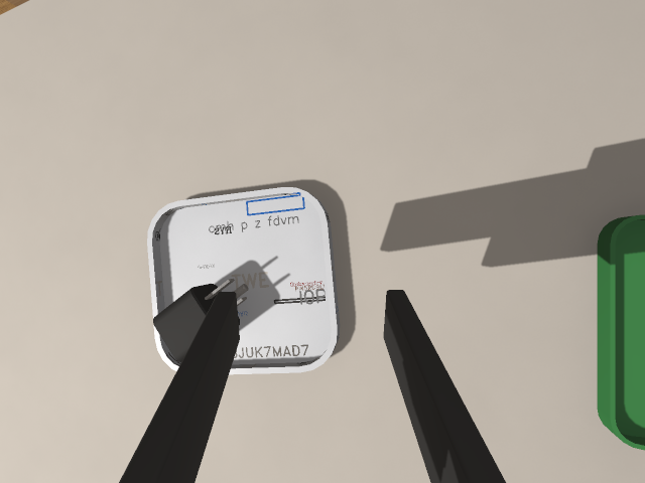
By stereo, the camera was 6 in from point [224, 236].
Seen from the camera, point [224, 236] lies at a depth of 6 in.
